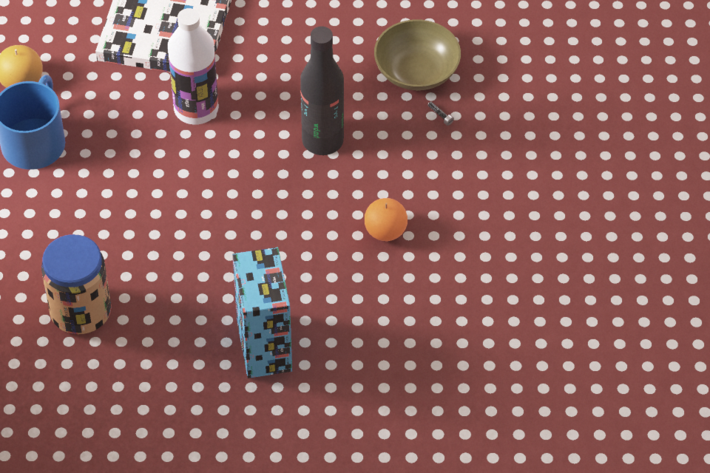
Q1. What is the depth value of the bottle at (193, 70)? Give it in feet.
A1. 10.5

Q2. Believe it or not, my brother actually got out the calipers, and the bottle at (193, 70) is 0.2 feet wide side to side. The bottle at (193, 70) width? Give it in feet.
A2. 0.2

